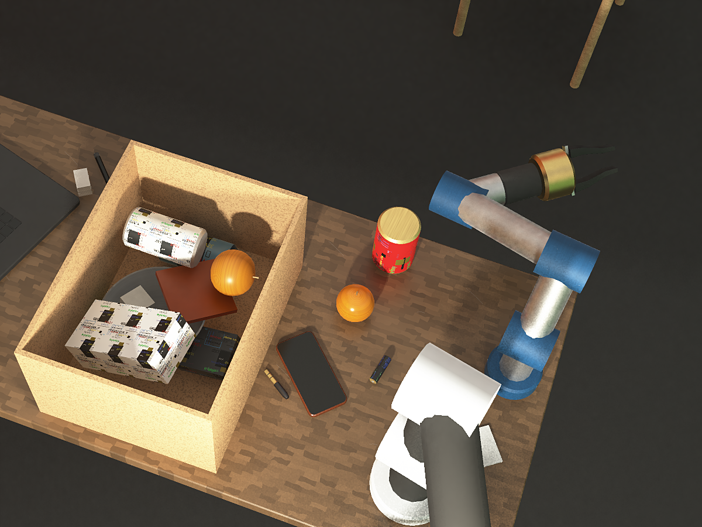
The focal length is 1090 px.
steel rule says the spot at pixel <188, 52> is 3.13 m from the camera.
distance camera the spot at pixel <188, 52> 3.13 m
